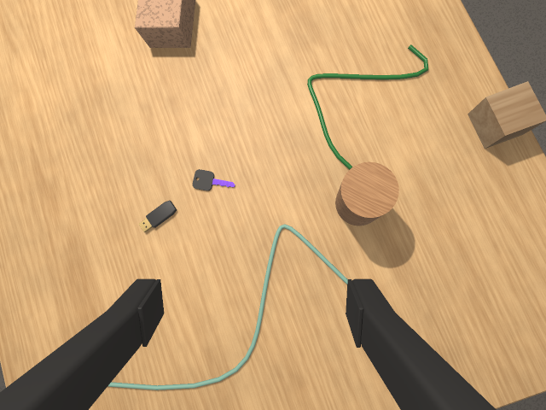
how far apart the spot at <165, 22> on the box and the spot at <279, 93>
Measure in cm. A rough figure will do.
15 cm.
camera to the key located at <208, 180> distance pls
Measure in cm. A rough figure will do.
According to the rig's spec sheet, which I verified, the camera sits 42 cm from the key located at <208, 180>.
42 cm.
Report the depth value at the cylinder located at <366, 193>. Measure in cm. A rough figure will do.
32 cm.
